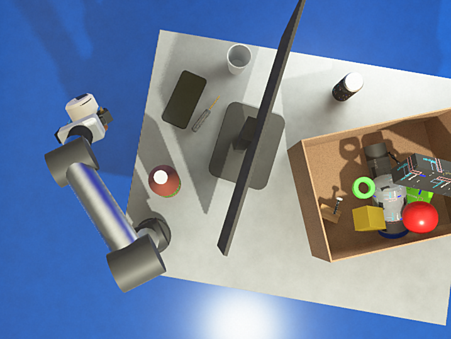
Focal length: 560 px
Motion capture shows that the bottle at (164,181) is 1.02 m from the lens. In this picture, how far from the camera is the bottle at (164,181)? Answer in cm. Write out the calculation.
Depth ≈ 102.0 cm (your figure)
There's nothing to calculate: the depth is 102.0 cm.
